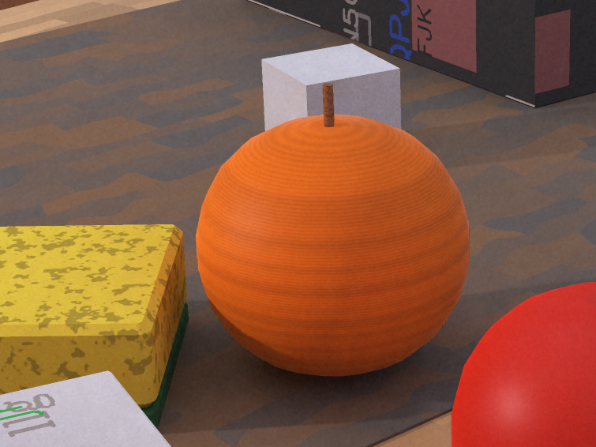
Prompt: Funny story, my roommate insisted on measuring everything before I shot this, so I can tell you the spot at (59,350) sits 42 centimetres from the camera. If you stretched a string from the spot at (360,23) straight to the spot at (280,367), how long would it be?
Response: About 29.1 centimetres

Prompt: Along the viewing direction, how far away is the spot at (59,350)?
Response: 42 centimetres

